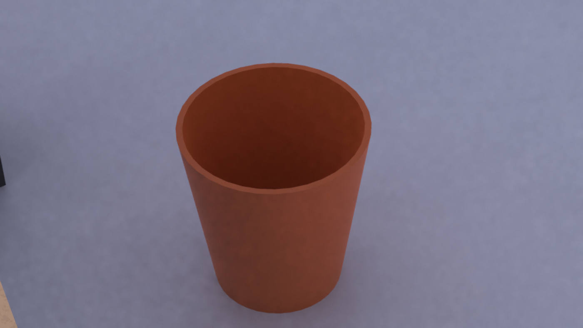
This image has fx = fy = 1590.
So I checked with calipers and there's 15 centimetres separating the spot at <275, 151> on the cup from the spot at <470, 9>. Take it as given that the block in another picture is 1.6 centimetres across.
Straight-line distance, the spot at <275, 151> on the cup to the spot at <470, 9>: 15 centimetres.
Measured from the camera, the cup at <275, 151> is 56.3 centimetres away.
